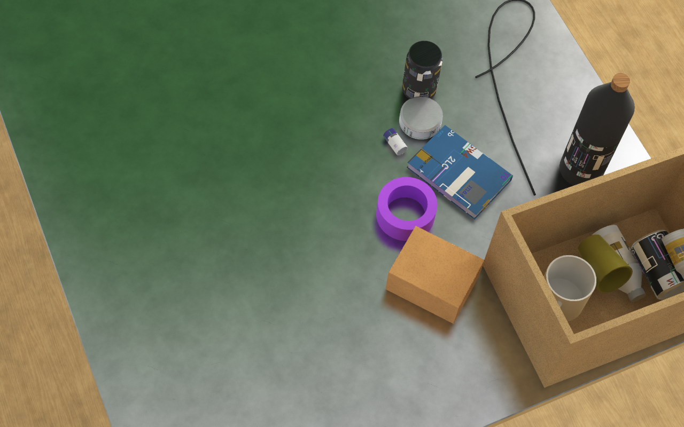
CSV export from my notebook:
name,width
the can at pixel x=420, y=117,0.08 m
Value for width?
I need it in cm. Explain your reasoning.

Physical span = 8.0 cm (as stated)
No estimate is needed, so the answer is 8.0 cm.
